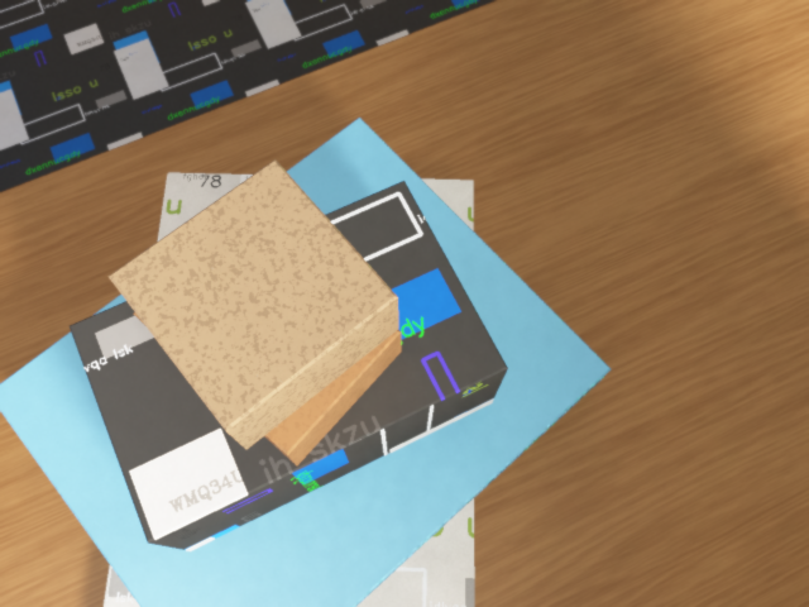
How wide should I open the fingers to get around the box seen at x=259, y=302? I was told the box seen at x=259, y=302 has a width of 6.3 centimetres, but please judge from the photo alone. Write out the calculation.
Distance from the camera ~ 23.4 cm
Opposite edges: (176, 364), (343, 235)
Apparent span = sqrt((343 - 176)**2 + (364 - 235)**2) = 211 px
Focal length ~ 790 px
Real span = distance from the camera * apparent span / focal length = 23.4 * 211 / 790 = 6.2 cm
